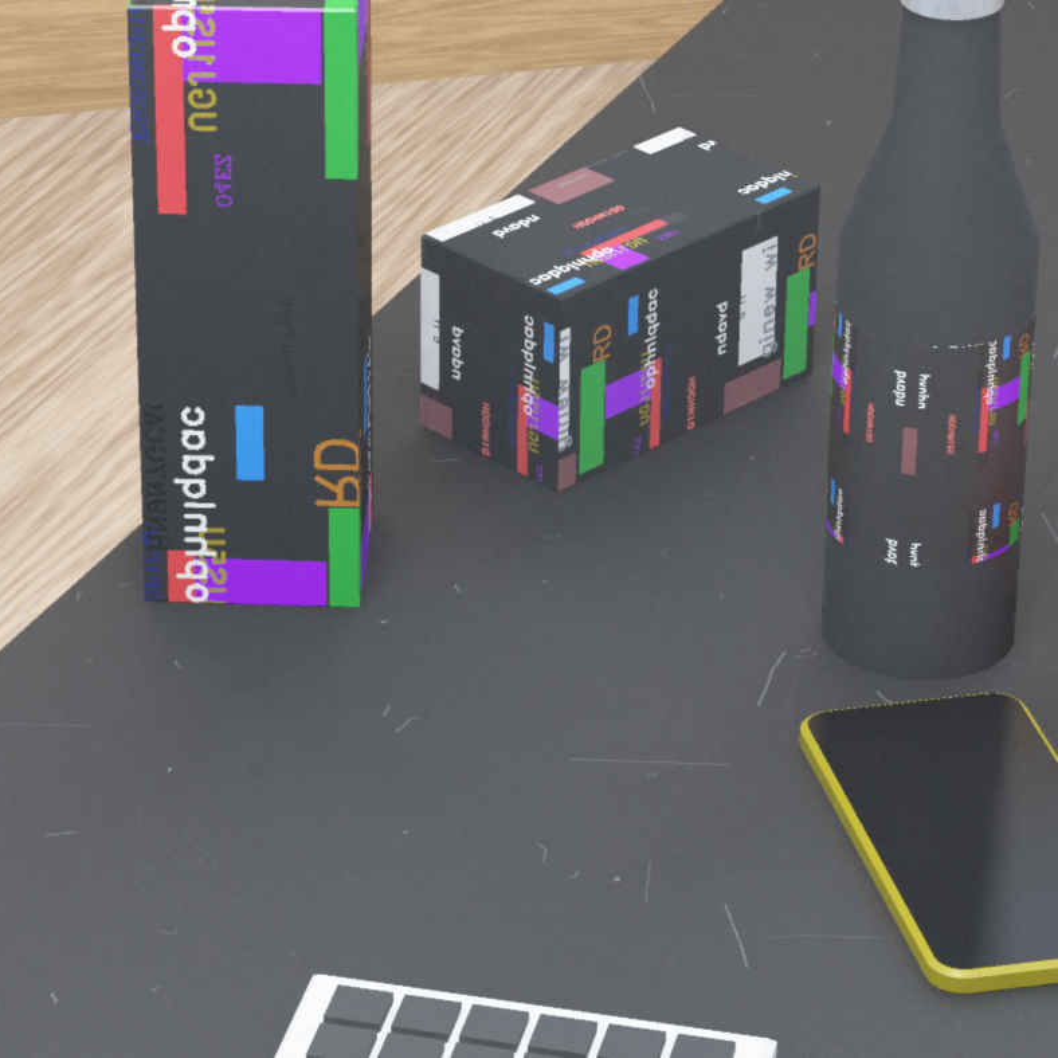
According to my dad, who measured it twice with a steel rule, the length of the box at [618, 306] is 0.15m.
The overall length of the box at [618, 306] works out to 0.15m.
